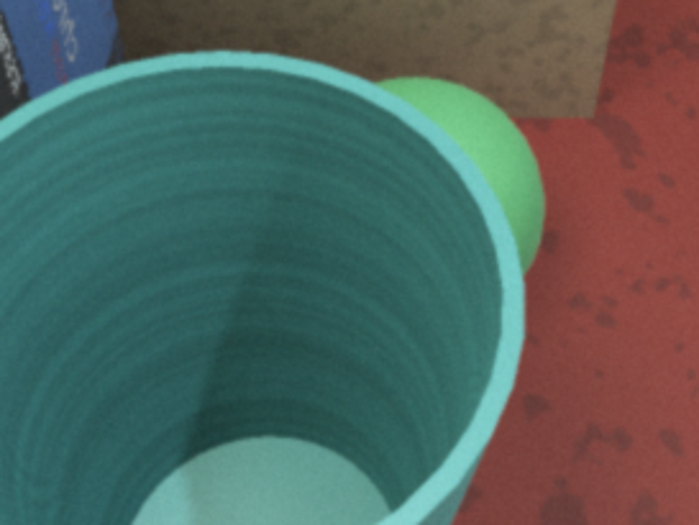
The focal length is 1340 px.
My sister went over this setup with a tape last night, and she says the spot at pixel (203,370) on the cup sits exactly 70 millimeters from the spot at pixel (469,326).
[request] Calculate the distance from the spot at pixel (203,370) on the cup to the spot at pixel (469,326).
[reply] 70 millimeters
